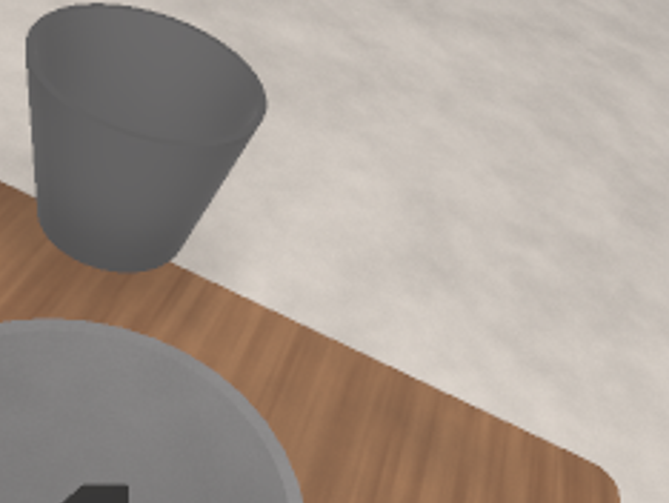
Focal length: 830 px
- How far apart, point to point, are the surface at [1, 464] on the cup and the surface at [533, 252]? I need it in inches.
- 13.6 inches
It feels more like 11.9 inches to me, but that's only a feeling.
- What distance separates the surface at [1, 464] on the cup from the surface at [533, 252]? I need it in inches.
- 13.6 inches
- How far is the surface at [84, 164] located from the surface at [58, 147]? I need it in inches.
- 0.4 inches
